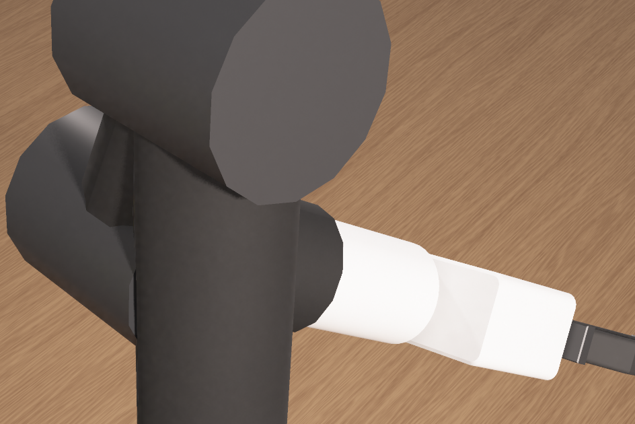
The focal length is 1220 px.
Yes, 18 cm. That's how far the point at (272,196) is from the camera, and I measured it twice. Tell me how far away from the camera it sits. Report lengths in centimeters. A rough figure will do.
18
